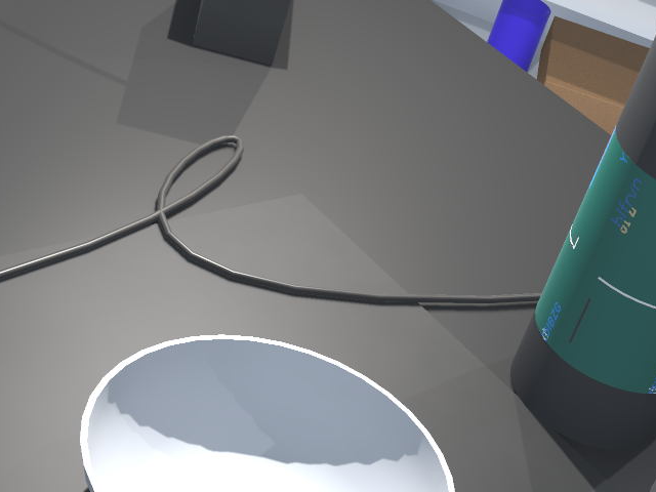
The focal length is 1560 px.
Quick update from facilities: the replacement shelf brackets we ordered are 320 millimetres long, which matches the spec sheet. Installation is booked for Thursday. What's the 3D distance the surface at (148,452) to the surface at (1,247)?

About 171 millimetres.

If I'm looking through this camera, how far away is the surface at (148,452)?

About 702 millimetres.

